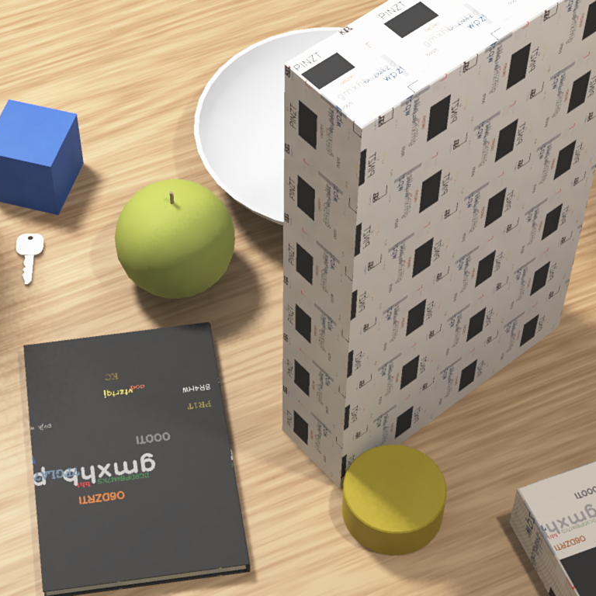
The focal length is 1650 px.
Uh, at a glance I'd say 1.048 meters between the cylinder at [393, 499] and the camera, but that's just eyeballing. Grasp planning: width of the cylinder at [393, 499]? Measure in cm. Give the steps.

Distance: about 99.1 cm
Edges: (342, 499), (445, 499)
Apparent span = 445 - 342 = 103 px
Physical span = distance * apparent span / focal length = 99.1 * 103 / 1650 = 6.2 cm
